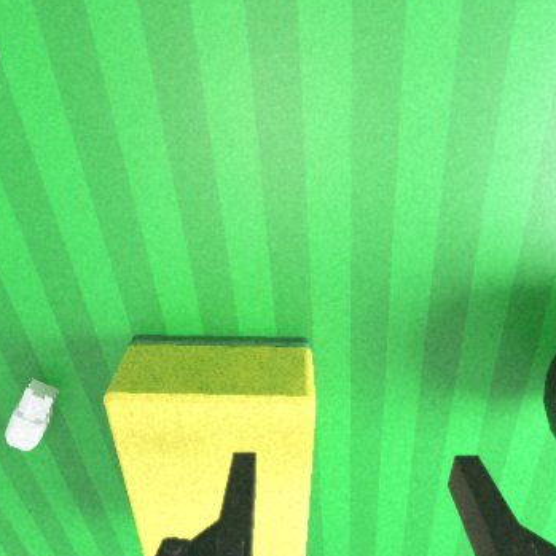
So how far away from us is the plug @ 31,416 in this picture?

The plug @ 31,416 sits about 19.3 cm away.

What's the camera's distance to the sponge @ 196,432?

That's 16 cm.

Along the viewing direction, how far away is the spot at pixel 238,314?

It's roughly 18.2 cm from the lens.

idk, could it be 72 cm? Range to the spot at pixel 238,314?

Depth: 18.2 cm.

